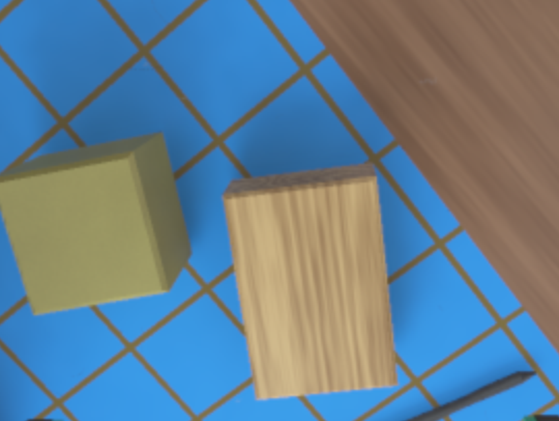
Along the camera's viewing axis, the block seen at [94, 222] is 18.5 cm out.
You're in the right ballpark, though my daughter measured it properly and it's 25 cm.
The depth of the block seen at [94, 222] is 25 cm.
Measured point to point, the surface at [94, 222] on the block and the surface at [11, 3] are 9.2 cm apart.
